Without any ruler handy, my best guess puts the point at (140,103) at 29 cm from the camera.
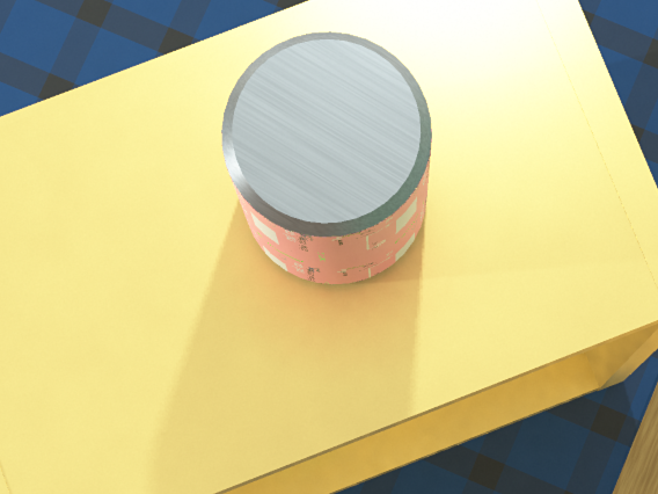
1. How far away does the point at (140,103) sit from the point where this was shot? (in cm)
roughly 78.6 cm
